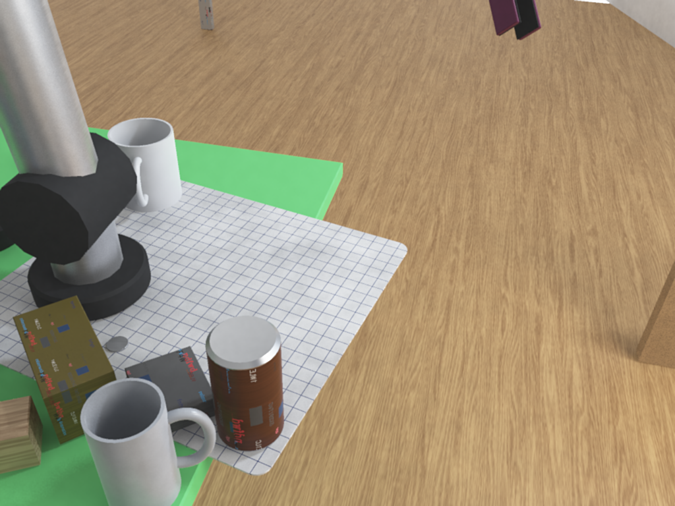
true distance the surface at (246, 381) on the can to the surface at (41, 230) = 301 mm
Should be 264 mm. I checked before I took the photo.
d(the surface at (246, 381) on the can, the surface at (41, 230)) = 264 mm
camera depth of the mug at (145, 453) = 455 mm
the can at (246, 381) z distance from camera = 489 mm
